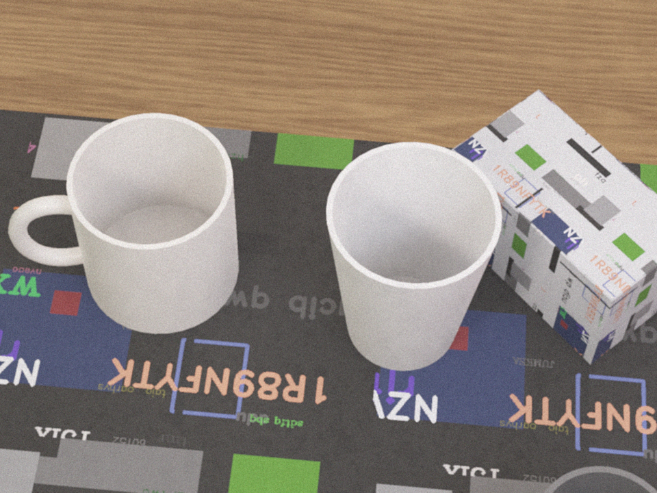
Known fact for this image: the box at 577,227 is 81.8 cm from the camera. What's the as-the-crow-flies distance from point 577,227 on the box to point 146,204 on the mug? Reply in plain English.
I get 25.6 cm.
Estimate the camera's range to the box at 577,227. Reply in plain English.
From what you told me, 81.8 cm.
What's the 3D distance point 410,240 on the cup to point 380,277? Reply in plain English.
I get 10.6 cm.
